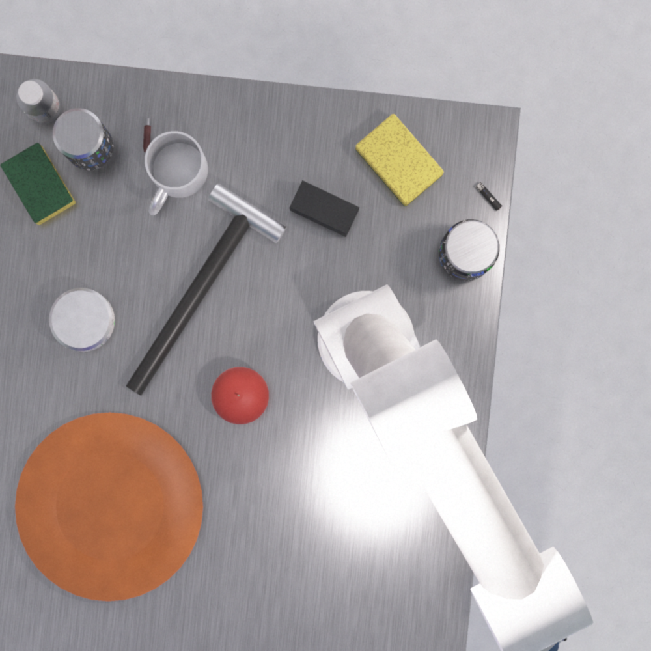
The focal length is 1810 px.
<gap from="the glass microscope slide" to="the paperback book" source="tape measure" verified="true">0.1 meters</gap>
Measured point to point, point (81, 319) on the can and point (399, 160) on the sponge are 0.5 meters apart.
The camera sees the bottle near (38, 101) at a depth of 2.4 meters.
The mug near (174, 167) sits 2.5 meters from the camera.
